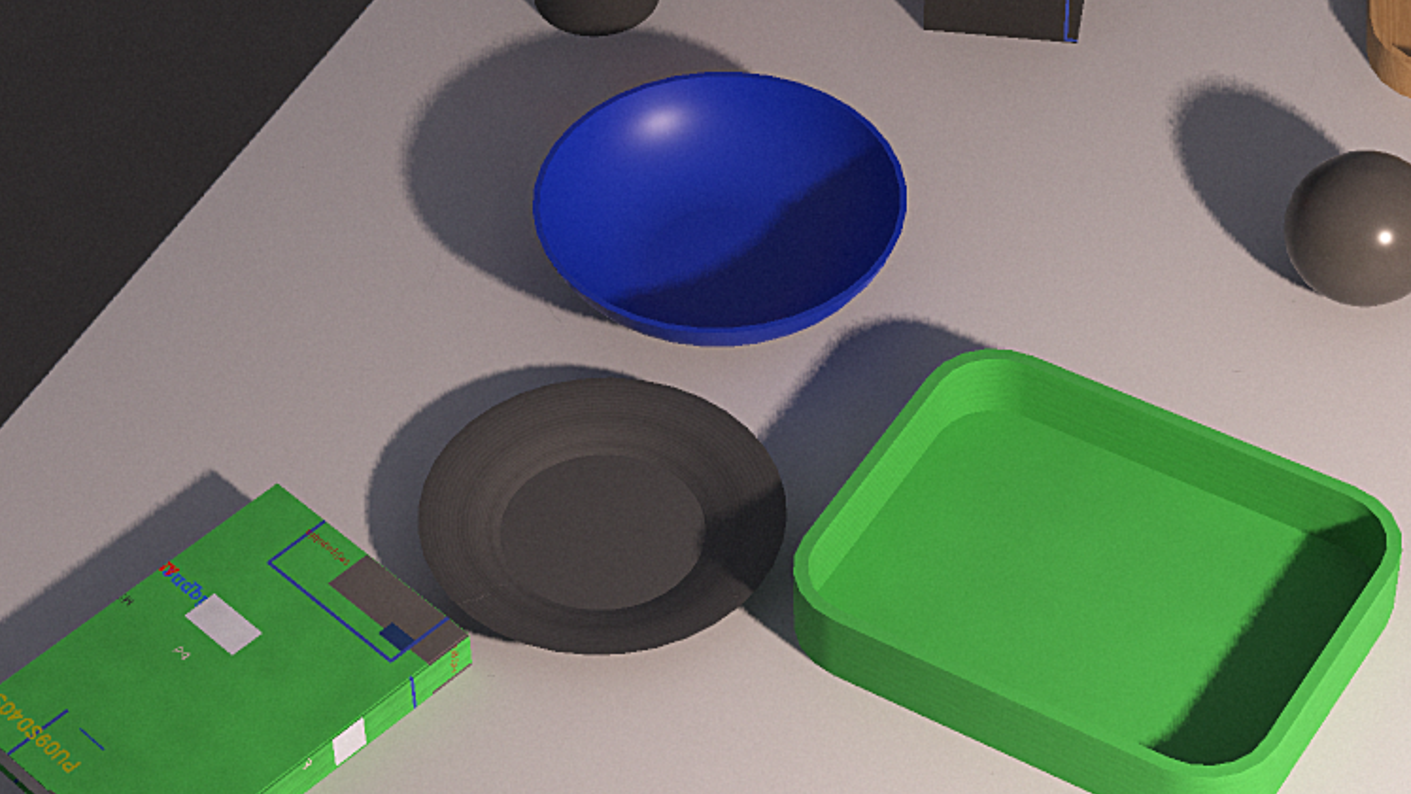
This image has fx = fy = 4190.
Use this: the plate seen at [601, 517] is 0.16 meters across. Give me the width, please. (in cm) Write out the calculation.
Actual size = 16.0 cm (from the question)
There's nothing to calculate: the width is 16.0 cm.
